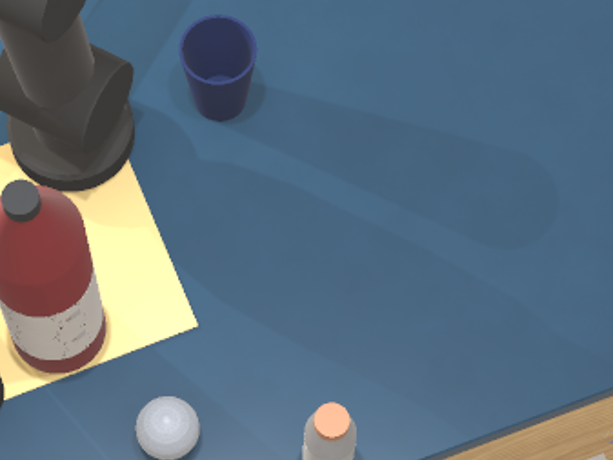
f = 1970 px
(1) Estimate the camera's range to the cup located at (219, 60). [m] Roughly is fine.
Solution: Depth: 1.9m.
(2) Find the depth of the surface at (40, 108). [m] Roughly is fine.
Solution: It's roughly 1.7m from the lens.
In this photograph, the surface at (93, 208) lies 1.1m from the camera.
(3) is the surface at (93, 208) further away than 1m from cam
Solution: yes
